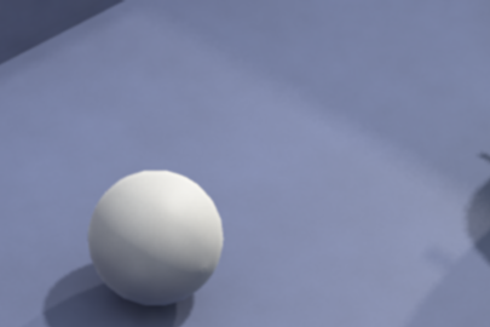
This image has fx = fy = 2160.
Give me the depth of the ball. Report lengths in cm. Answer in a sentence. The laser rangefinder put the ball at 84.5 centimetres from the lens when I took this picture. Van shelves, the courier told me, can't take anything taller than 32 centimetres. In camera coordinates, the ball has a depth of 84.5 centimeters.
